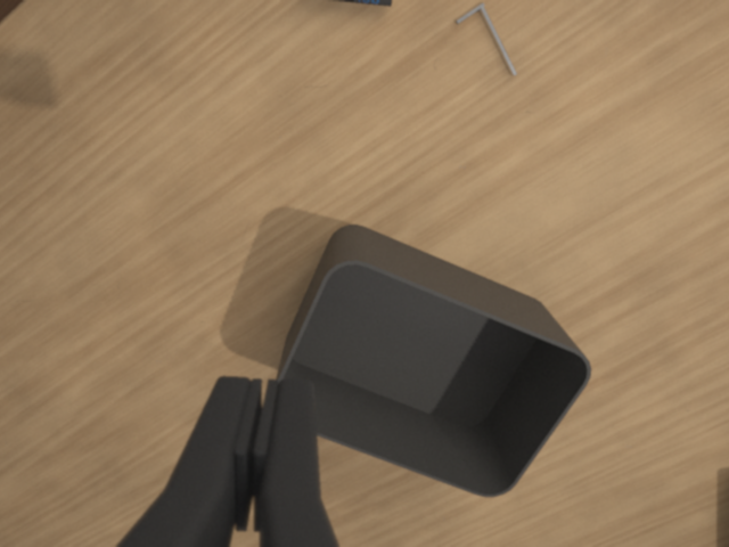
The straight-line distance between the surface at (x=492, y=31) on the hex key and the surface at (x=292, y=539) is 33 cm.
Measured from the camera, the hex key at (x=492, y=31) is 33 cm away.
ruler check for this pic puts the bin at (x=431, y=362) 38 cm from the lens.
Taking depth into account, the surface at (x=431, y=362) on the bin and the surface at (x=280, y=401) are 30 cm apart.
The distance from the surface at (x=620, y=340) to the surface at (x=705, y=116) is 15 cm.
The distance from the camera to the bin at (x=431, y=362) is 38 cm.
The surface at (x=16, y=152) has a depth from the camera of 32 cm.
